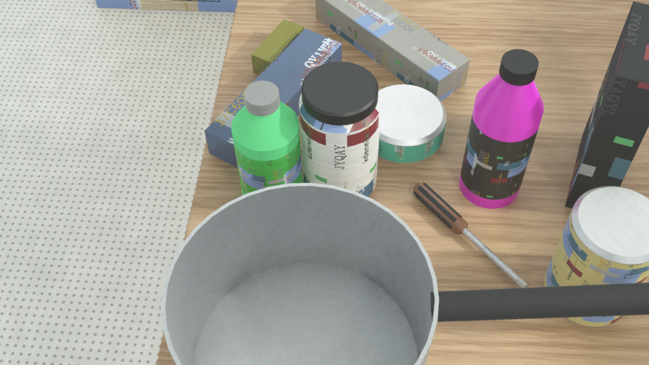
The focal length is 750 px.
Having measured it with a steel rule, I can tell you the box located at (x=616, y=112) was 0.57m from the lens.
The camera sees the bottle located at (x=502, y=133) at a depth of 0.594m.
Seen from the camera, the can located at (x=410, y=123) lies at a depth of 0.693m.
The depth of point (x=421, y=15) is 0.835m.
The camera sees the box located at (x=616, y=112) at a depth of 0.57m.
